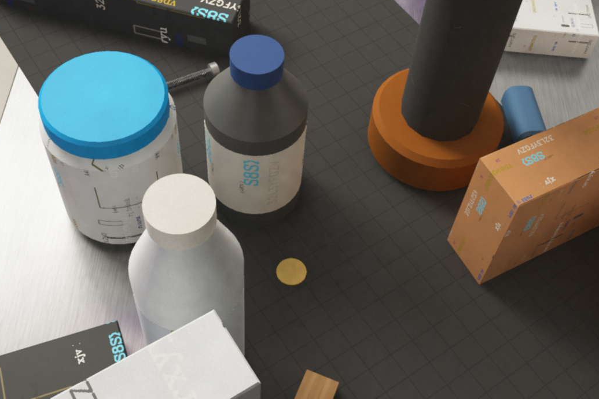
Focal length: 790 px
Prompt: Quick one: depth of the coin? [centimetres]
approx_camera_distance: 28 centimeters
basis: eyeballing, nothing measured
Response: Depth: 50 centimeters.

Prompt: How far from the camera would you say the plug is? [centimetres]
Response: Its depth is about 57 centimeters.

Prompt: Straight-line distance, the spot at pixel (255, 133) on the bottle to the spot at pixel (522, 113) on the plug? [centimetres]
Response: Around 22 centimeters.

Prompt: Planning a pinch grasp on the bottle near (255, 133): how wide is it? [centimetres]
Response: Looks like 5.9 centimeters.

